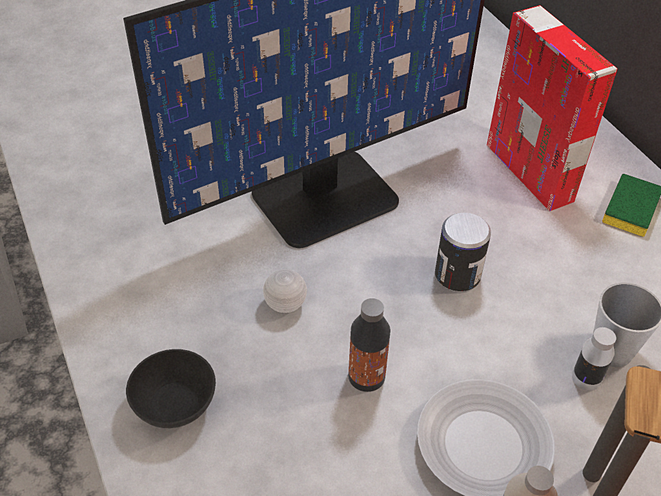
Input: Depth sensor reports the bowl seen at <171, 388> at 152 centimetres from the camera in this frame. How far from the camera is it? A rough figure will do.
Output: It's 152 centimetres.
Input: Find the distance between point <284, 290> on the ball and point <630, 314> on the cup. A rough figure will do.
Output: I get 66 centimetres.
